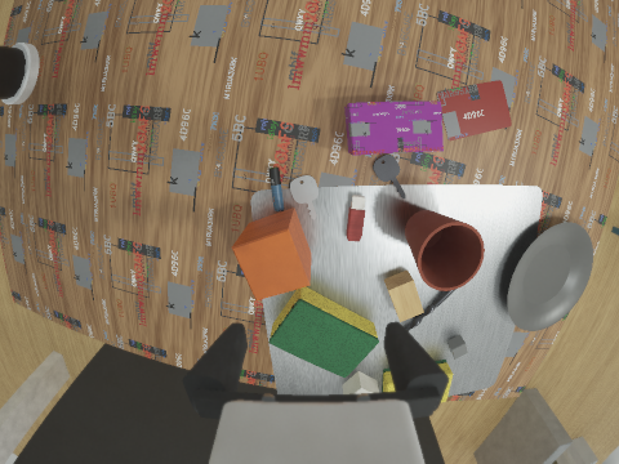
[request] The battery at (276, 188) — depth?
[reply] 0.305 m.
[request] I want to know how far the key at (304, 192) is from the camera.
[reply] 0.313 m.
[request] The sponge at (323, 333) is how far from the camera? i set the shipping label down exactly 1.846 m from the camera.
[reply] 0.325 m.
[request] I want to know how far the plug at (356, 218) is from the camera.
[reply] 0.311 m.
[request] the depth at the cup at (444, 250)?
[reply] 0.307 m.
